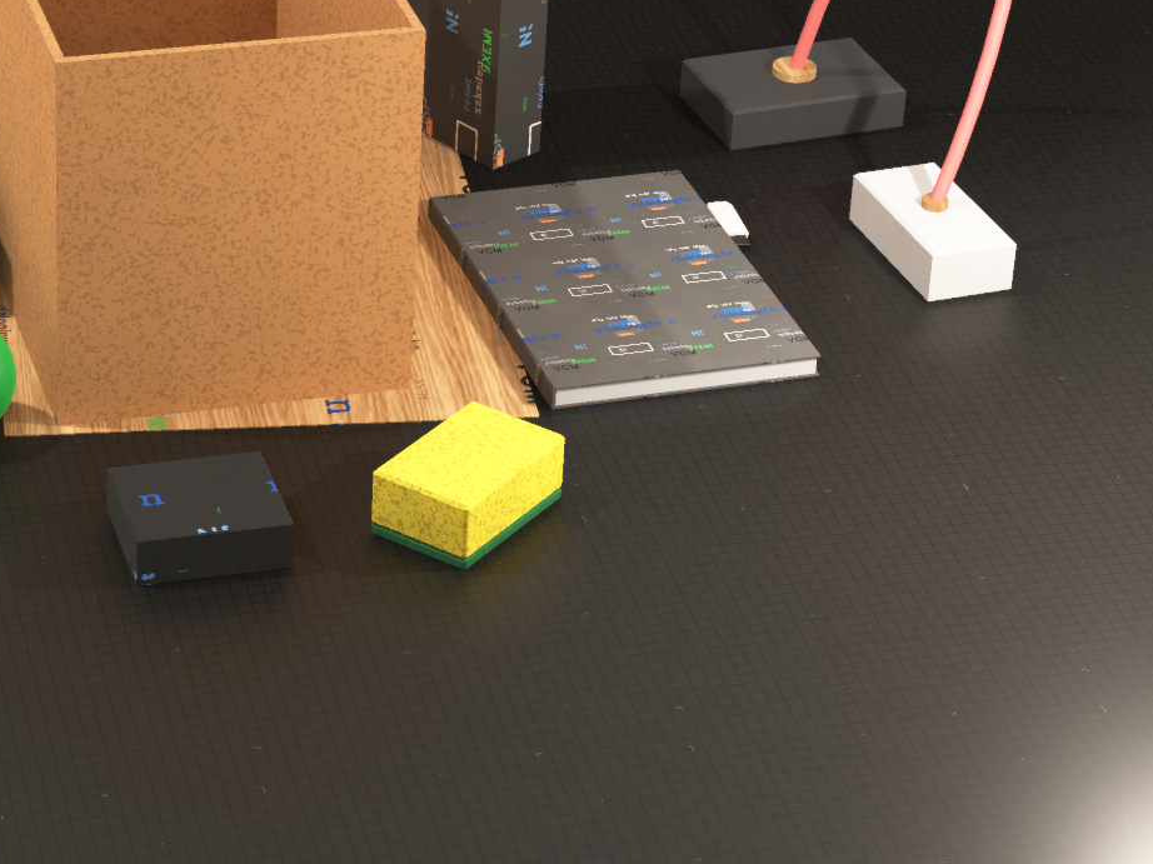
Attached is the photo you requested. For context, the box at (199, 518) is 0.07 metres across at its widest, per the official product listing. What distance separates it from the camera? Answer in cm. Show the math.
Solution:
Physical span = 7.0 cm (your figure)
Endpoints: (114, 527), (286, 507)
Span in pixels = √((286 - 114)² + (527 - 507)²) = 173 px
Focal length ≈ 4260 px
Depth = focal length × physical span / span in pixels = 4260 × 7.0 / 173 = 172.4 cm
